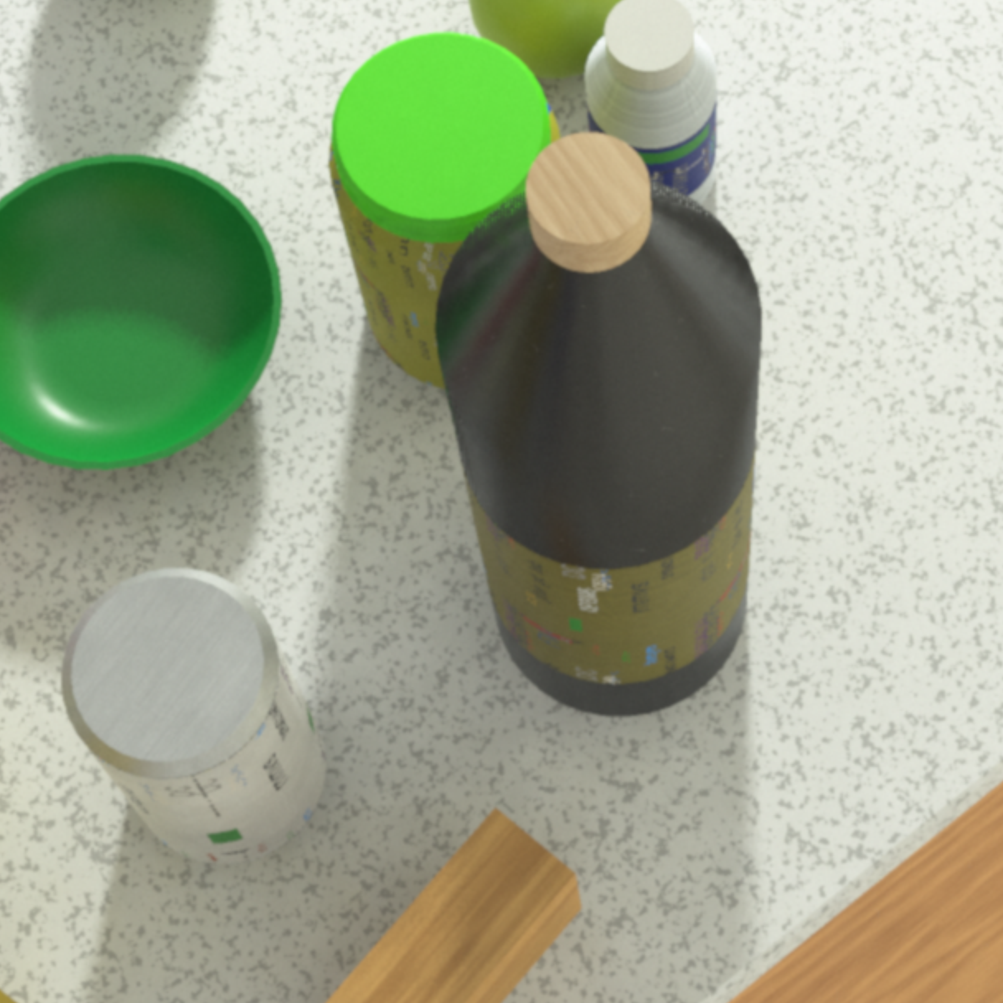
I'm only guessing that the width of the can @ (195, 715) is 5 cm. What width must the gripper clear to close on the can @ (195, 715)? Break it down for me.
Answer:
Depth ~ 83.6 cm
Edge pixels: (101, 764), (290, 670)
Size in the image = sqrt((290 - 101)**2 + (764 - 670)**2) = 211 px
Focal length ~ 2780 px
Real size = depth * size in the image / focal length = 83.6 * 211 / 2780 = 6.3 cm
